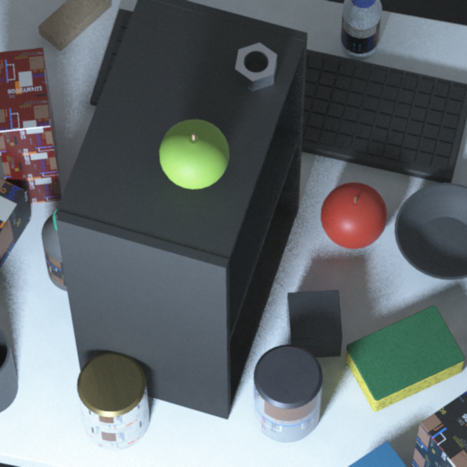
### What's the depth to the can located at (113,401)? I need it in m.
Approximately 2.51 meters

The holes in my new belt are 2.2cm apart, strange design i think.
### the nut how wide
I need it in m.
Approximately 0.04 meters

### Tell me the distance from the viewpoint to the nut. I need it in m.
Approximately 2.34 meters

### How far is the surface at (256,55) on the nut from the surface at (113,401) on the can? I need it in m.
Approximately 0.42 meters

